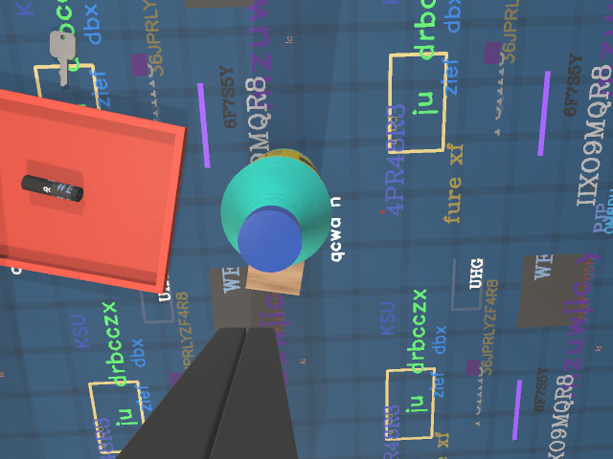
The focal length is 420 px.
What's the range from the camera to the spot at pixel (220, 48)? 38cm
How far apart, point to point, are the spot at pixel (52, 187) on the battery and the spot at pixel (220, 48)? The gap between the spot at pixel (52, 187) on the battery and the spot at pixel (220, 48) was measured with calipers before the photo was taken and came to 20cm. 20cm
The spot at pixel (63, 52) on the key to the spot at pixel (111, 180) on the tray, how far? 12cm
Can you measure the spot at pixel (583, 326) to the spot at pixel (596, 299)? 3cm
